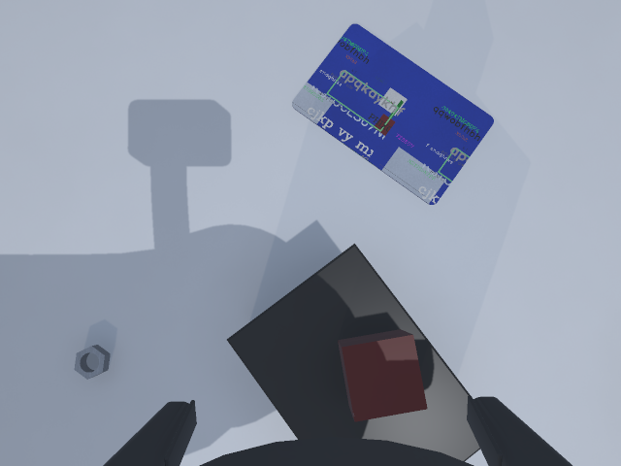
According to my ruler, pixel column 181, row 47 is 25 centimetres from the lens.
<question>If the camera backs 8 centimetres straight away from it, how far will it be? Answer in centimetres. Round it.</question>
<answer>33 centimetres</answer>
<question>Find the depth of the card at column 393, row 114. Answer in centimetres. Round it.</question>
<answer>roughly 25 centimetres</answer>
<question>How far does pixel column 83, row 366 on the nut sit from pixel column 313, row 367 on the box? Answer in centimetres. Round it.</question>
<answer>roughly 12 centimetres</answer>
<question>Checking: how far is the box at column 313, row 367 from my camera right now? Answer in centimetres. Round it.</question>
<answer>roughly 17 centimetres</answer>
